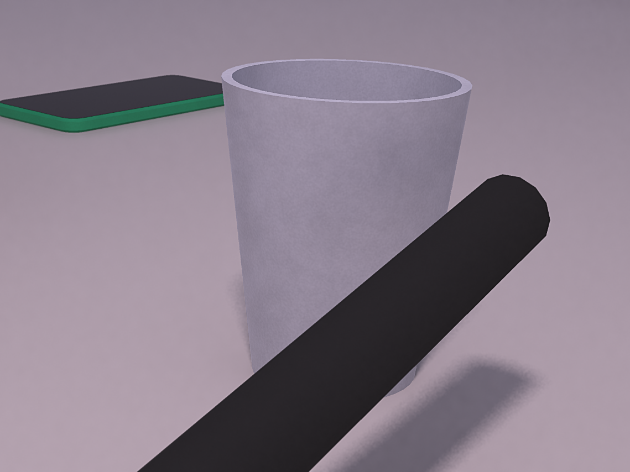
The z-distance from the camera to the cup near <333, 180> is 13 inches.
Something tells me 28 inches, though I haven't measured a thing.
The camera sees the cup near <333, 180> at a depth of 13 inches.
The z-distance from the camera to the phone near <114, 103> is 28.8 inches.
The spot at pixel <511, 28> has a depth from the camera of 47.6 inches.
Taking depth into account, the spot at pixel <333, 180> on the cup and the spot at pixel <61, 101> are 17.2 inches apart.
